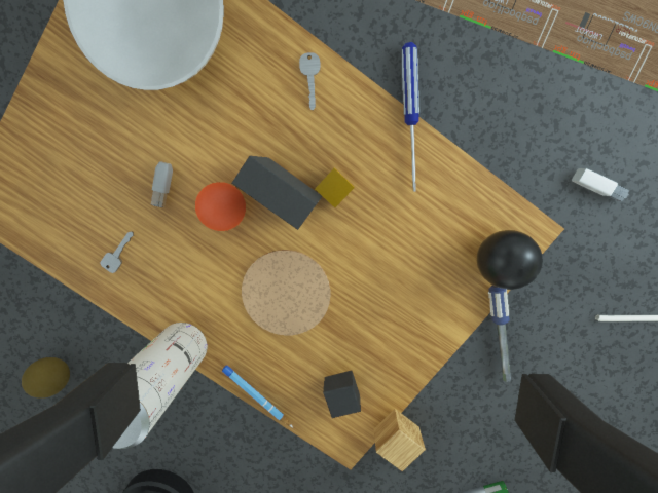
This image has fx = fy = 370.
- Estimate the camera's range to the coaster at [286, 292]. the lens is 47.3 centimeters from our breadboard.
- 39.7 centimeters
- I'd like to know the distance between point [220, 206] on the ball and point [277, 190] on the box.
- 6.9 centimeters
